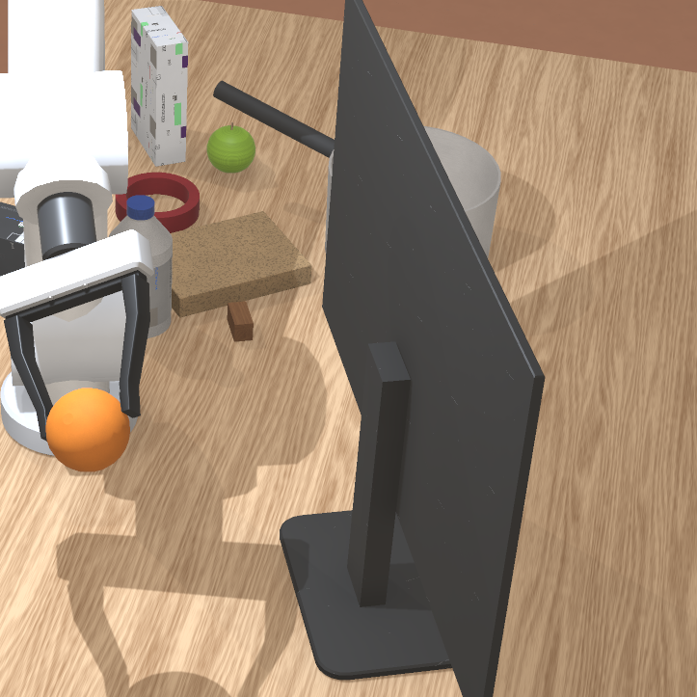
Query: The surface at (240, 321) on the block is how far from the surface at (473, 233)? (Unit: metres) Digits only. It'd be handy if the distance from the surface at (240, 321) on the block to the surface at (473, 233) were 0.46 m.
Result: 0.71
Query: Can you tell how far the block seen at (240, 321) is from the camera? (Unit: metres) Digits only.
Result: 2.21
